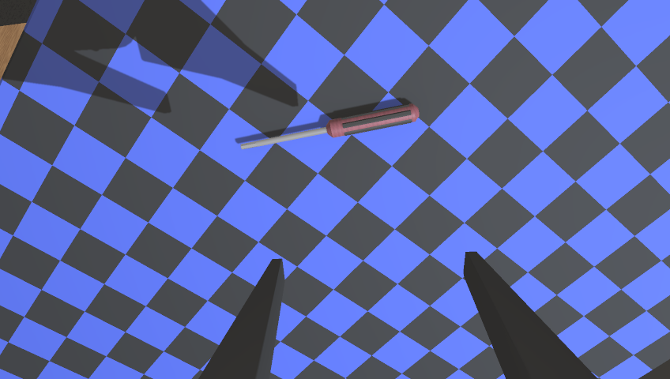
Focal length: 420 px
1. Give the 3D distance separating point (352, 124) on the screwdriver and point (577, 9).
Estimated: 13.8 centimetres.
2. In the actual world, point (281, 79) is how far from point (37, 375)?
roughly 33.1 centimetres
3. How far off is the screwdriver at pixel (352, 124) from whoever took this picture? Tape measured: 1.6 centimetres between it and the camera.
1.6 centimetres can't be right. It looks like about 24.8 centimetres.
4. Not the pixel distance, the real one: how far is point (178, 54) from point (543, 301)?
It's about 31 centimetres.
